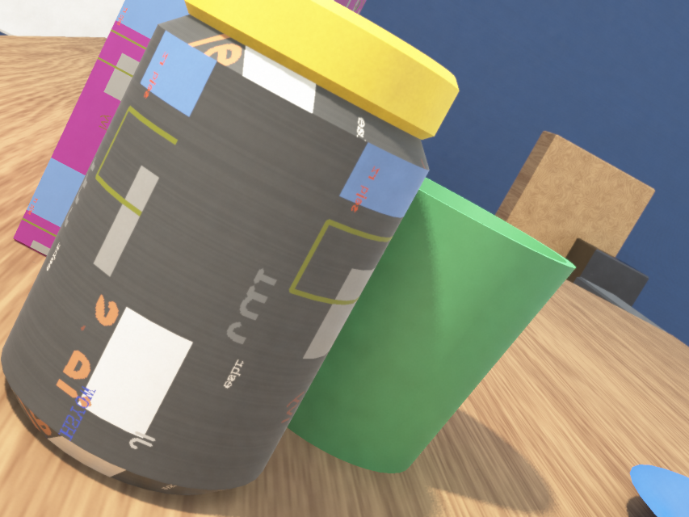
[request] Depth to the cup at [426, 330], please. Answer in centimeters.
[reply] 24.2 centimetres
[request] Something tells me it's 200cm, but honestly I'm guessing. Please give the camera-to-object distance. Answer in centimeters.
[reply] 24.2 centimetres
